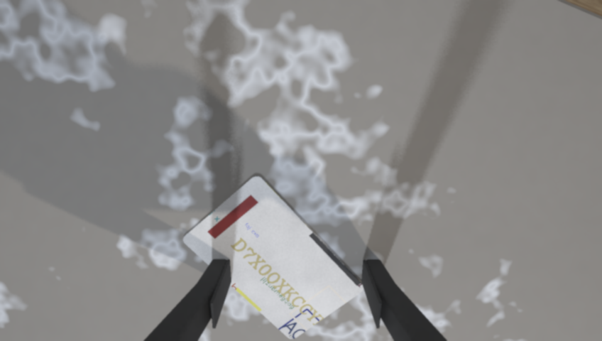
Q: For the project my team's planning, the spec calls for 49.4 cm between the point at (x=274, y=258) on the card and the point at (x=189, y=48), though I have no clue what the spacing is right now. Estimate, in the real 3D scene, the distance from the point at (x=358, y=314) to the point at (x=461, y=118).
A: 11.6 cm.
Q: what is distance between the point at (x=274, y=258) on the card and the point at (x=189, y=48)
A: 10.8 cm.
